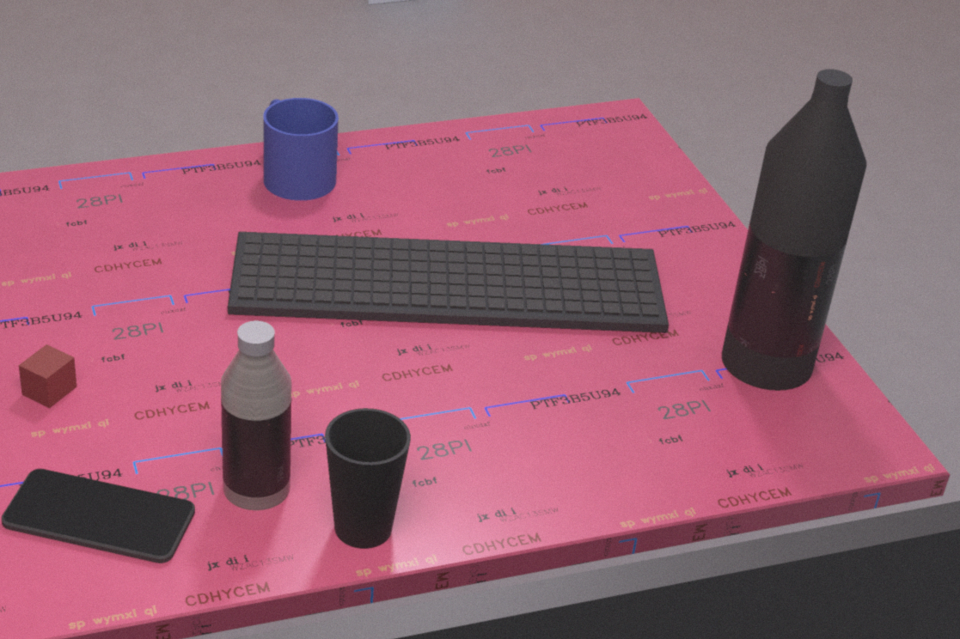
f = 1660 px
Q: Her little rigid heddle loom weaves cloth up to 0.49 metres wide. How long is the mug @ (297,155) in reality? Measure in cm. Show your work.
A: Distance from the camera: about 180.5 cm
Opposite edges: (300, 98), (300, 200)
Span in the image = 200 - 98 = 102 px
Physical span = distance from the camera * span in the image / focal length = 180.5 * 102 / 1660 = 11.1 cm
